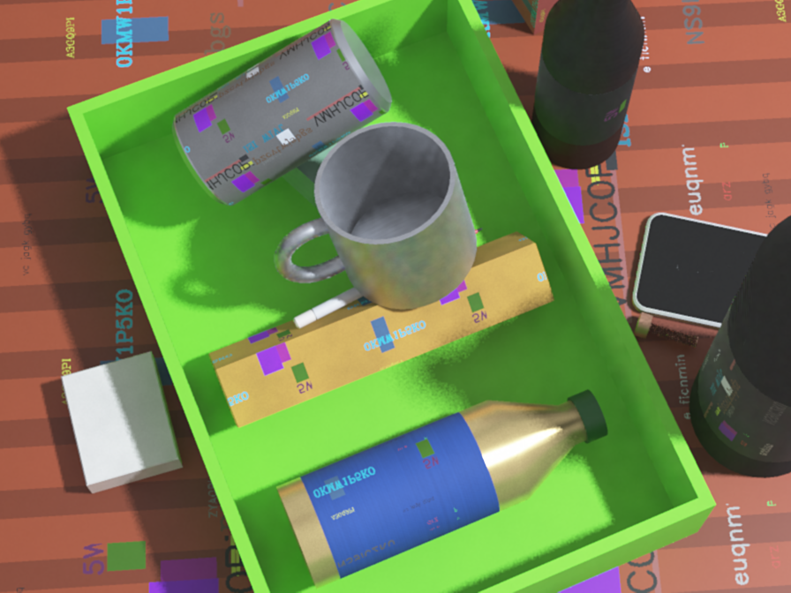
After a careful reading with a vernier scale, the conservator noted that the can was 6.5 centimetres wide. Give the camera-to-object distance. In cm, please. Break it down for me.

Physical size: about 6.5 cm (as stated)
Endpoints: (252, 67), (308, 159)
Size in pixels = sqrt((308 - 252)^2 + (159 - 67)^2) = 108 px
Focal length: about 1830 px
Depth = focal length * physical size / size in pixels = 1830 * 6.5 / 108 = 110.1 cm
